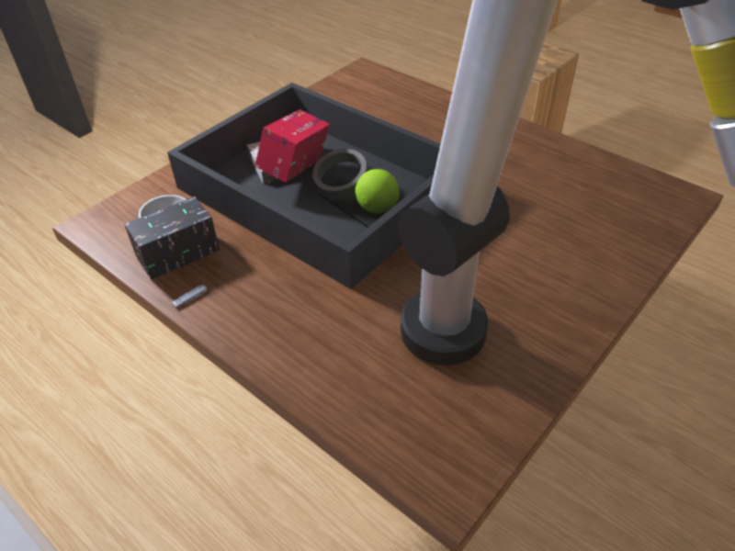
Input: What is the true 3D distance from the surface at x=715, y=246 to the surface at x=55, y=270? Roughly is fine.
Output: approx 2.25 m
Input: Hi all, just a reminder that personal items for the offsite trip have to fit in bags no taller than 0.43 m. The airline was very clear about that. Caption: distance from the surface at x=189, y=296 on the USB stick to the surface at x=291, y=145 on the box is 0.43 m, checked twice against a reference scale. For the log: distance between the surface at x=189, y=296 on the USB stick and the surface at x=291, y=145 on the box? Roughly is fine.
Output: The answer is 0.43 m.
